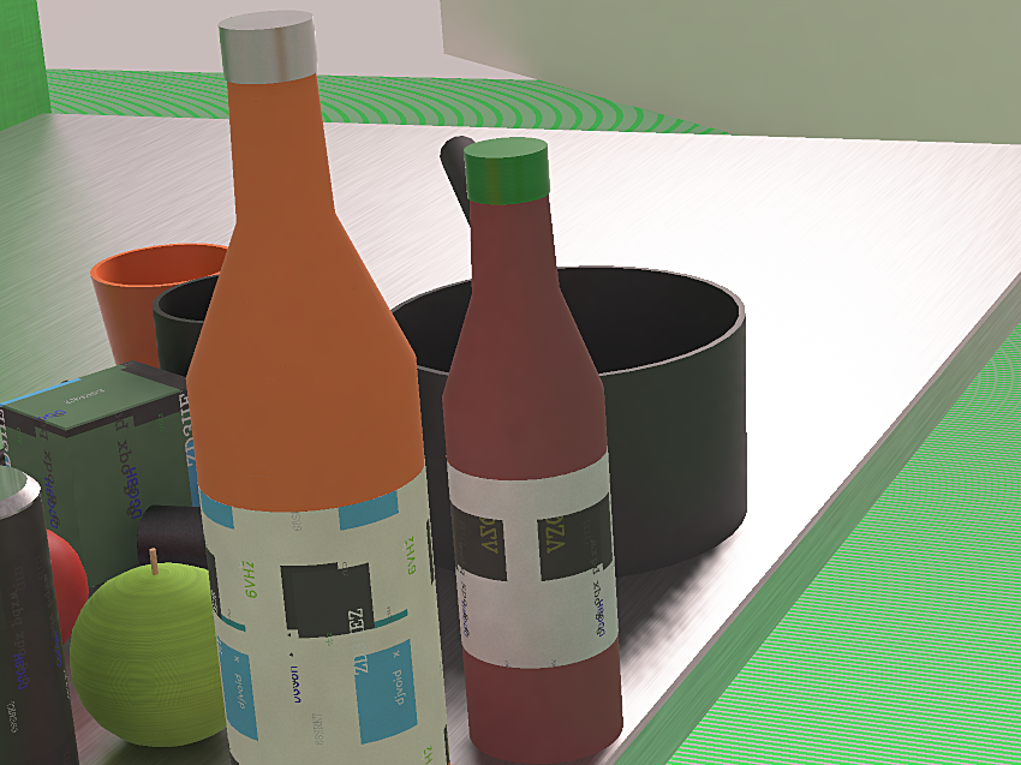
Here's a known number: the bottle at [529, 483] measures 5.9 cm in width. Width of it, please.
5.9 cm
